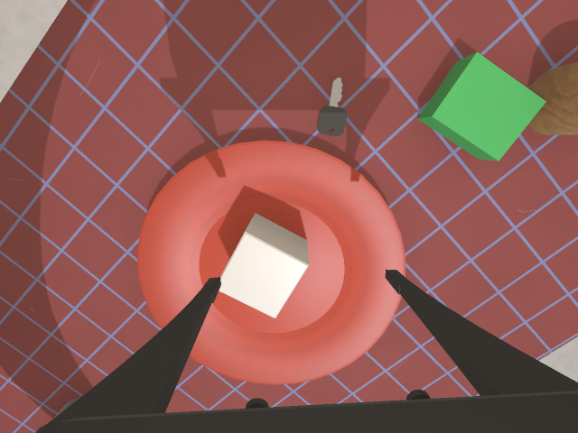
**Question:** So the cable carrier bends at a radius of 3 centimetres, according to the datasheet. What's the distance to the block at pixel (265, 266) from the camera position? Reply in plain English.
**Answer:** Looks like 19.4 centimetres.

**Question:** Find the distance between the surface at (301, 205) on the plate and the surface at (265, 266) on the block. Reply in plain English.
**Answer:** Straight line: 6.5 centimetres.

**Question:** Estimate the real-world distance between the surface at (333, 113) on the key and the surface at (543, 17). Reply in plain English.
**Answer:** About 15.8 centimetres, straight-line.

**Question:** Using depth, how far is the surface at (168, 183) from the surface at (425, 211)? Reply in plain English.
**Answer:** roughly 21.3 centimetres

